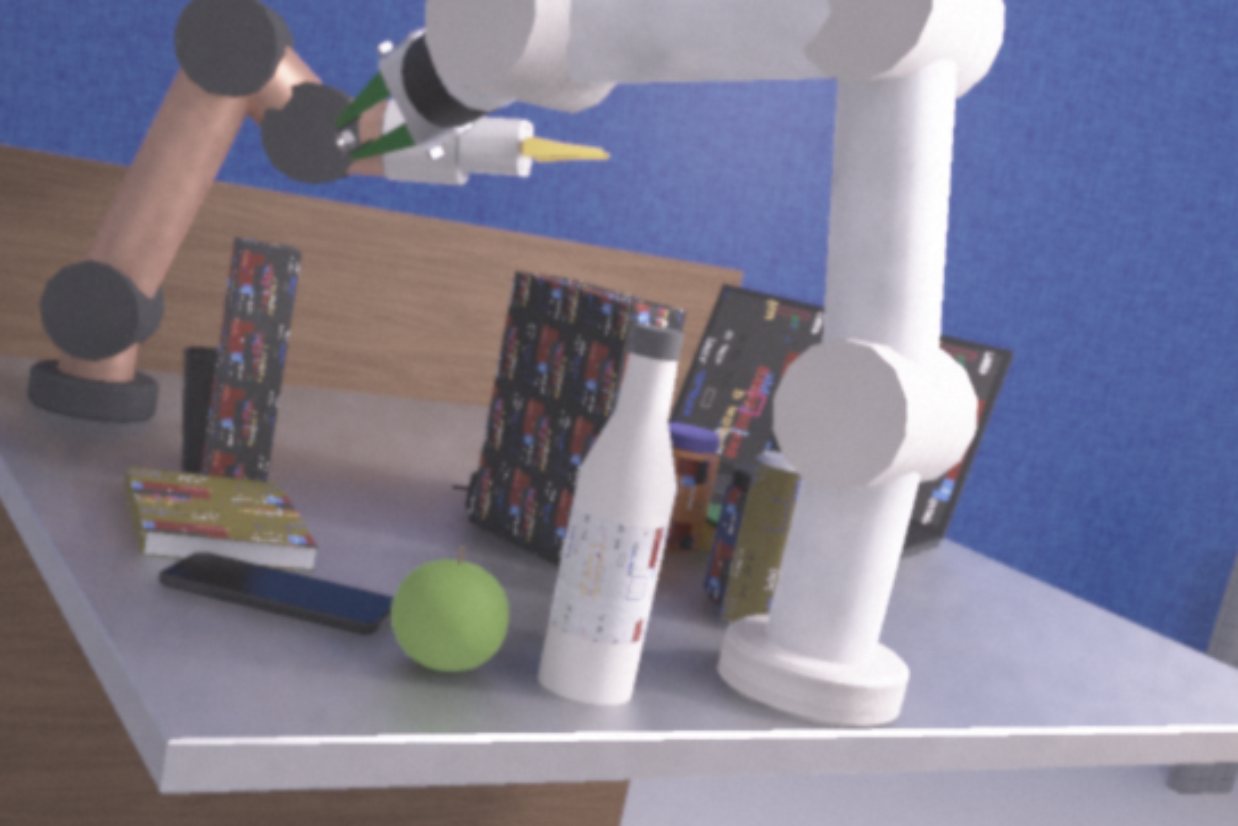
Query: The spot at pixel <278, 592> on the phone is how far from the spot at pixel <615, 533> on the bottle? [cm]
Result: ~24 centimetres
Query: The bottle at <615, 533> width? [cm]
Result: Close to 5.8 centimetres.
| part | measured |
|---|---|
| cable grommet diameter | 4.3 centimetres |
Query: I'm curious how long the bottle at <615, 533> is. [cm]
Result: Roughly 23 centimetres.
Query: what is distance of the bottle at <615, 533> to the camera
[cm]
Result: It's roughly 92 centimetres from the lens.
